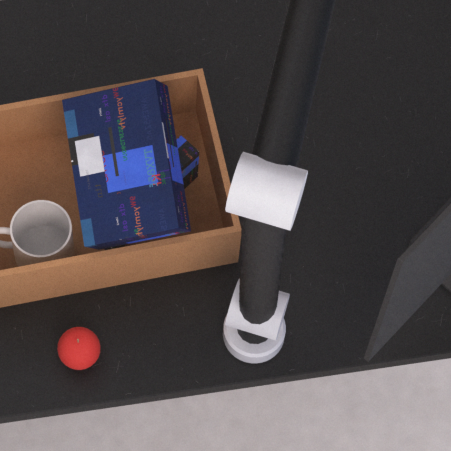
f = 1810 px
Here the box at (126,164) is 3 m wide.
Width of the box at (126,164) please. I think there's been a mix-up: it looks like 0.15 m, not 3 m.
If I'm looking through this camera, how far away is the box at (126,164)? 2.49 m.
